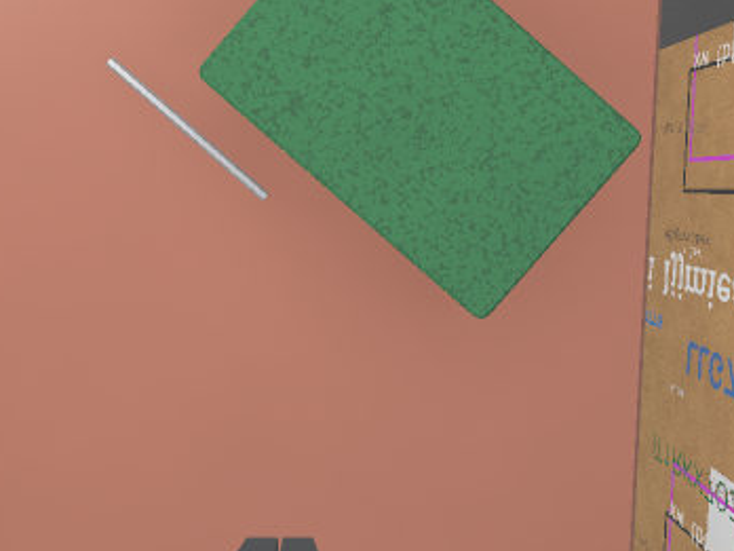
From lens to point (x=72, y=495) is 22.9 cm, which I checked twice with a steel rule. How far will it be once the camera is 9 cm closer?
13.9 cm.

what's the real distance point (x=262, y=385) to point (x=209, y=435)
Approx. 2 cm.

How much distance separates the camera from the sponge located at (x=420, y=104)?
Approx. 19.7 cm.

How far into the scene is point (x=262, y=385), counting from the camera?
Approx. 22.9 cm.

